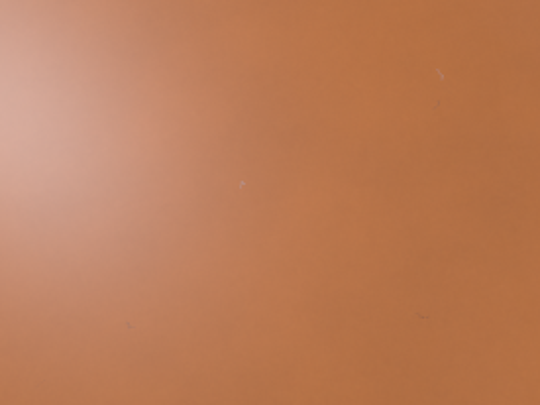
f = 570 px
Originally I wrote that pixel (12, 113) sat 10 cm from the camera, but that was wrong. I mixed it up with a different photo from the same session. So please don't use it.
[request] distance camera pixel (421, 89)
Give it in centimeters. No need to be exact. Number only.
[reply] 18
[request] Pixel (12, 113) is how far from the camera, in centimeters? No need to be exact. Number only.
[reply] 19
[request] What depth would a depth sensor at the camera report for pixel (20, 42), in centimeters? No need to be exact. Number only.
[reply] 20
